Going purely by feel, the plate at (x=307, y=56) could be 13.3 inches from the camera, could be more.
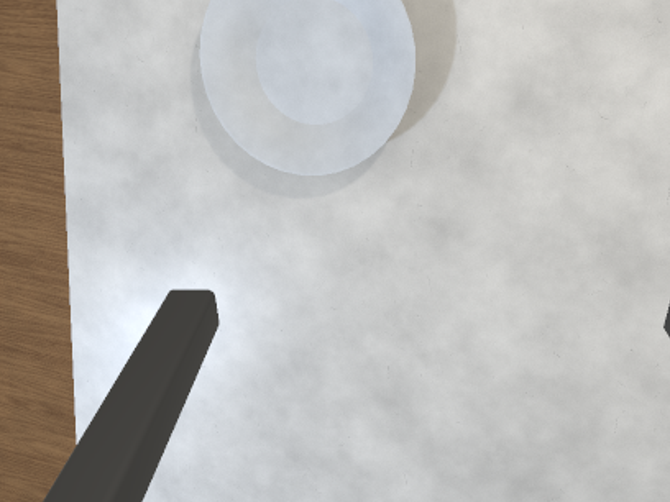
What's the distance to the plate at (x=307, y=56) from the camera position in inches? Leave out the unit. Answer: 17
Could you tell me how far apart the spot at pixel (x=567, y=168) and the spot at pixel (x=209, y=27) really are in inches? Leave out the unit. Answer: 10.8
